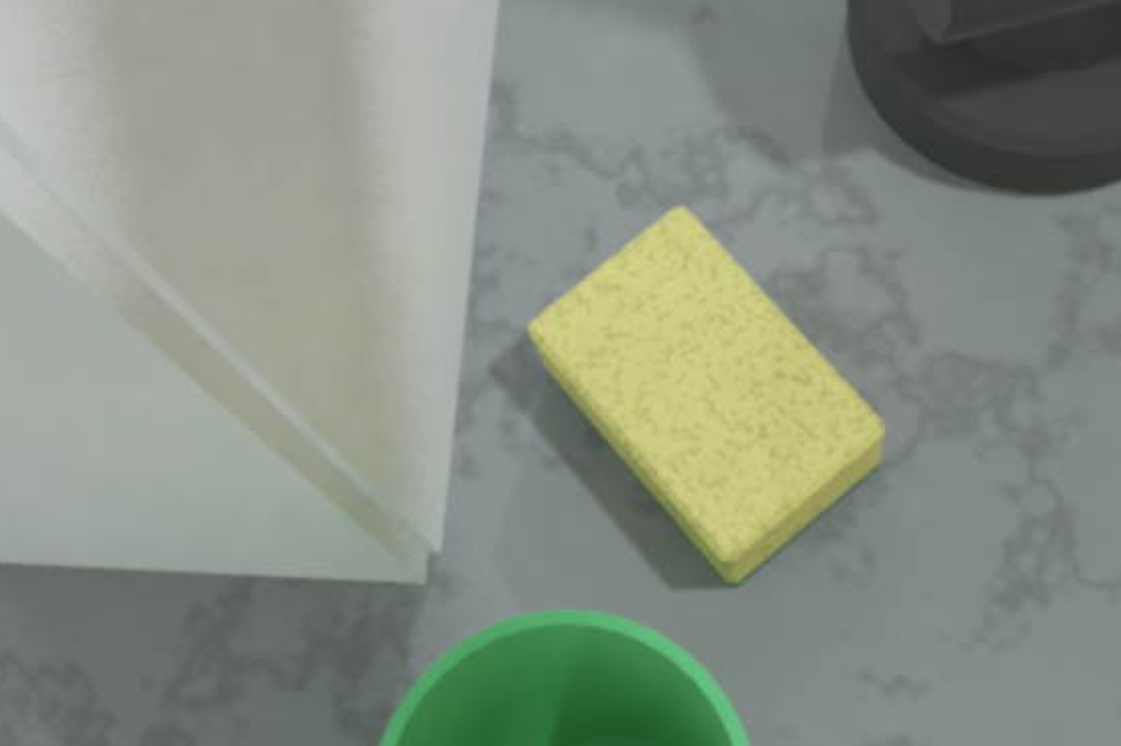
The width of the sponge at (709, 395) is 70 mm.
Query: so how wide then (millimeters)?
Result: 70
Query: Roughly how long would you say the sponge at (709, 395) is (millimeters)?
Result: 109
